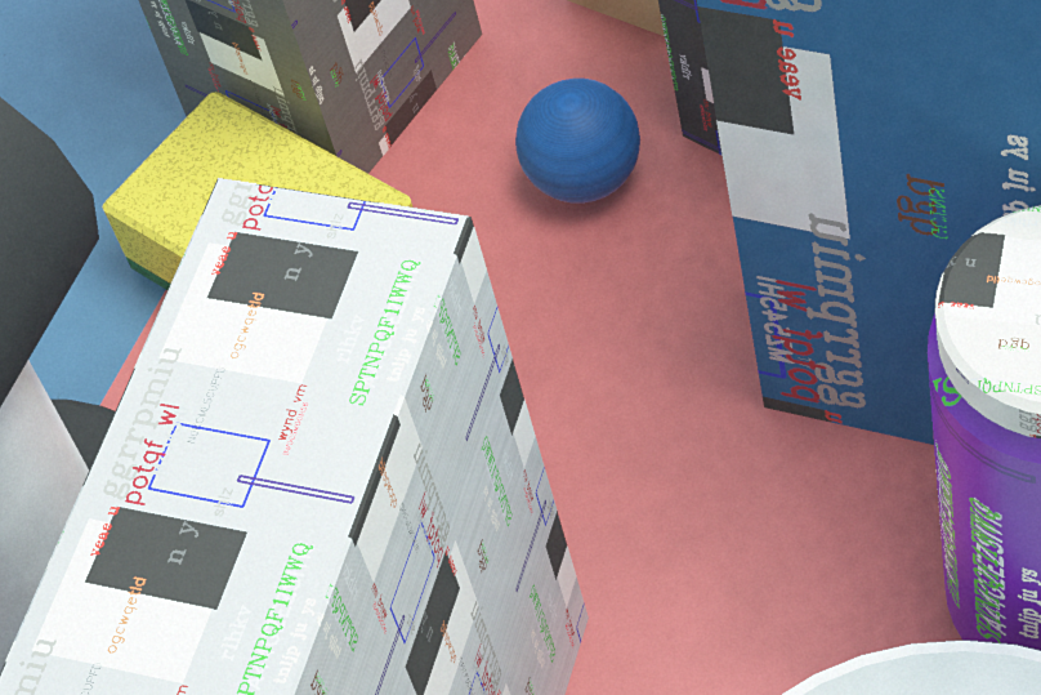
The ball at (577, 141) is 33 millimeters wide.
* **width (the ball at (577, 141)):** 33 millimeters
